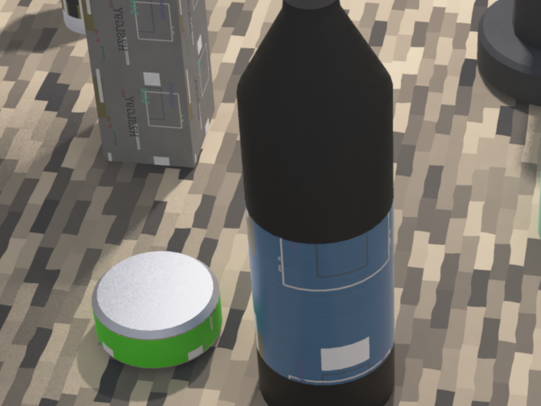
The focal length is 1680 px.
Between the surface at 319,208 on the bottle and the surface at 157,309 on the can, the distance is 7.8 inches.
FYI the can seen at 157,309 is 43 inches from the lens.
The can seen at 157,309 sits 43 inches from the camera.
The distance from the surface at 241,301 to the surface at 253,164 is 8.8 inches.
